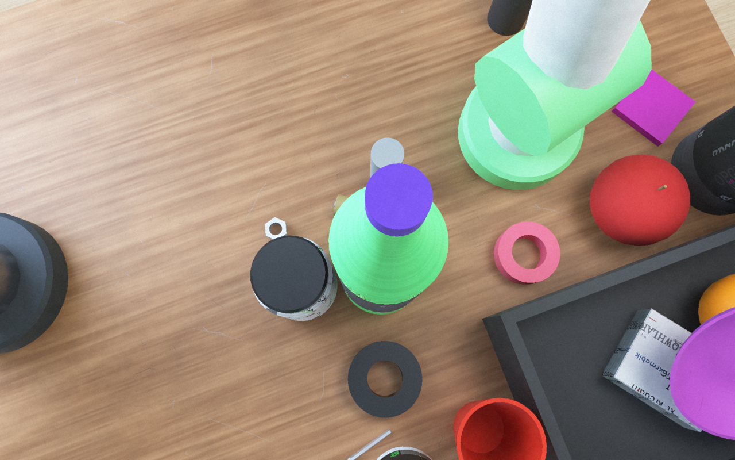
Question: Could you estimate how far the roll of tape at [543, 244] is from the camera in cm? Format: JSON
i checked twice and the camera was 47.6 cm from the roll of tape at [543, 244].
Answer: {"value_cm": 47.6}

